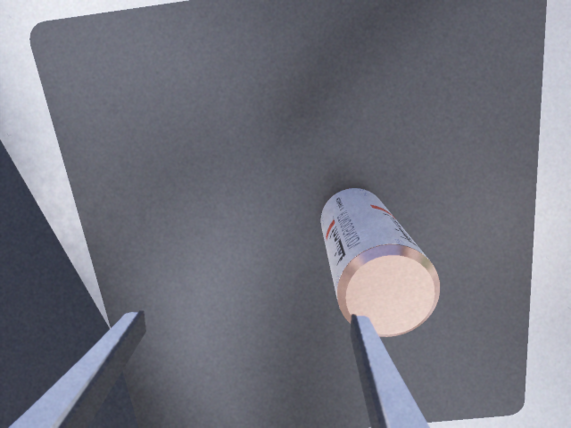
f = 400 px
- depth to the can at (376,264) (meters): 0.199
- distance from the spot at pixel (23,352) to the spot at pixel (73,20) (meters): 0.511
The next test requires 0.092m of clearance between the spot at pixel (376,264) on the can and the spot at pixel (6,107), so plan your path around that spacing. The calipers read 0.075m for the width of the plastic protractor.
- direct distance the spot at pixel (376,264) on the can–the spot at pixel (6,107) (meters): 0.307
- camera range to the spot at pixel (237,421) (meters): 0.394
